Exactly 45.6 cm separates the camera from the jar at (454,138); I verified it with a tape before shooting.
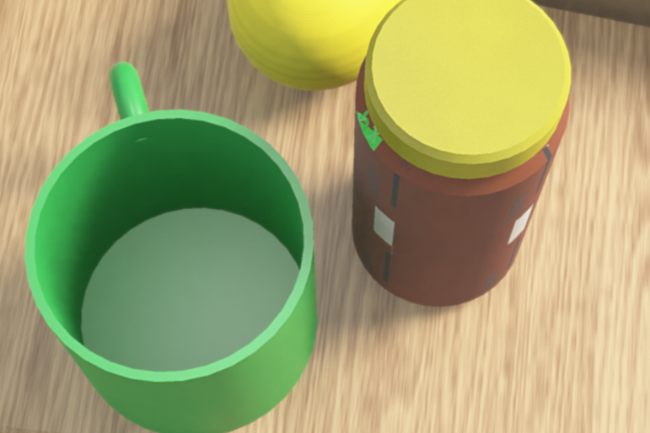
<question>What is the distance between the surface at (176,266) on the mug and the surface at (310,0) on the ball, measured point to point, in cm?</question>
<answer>13.6 cm.</answer>
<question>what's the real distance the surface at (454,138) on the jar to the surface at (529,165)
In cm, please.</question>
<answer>3.6 cm.</answer>
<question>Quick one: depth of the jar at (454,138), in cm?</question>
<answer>45.6 cm.</answer>
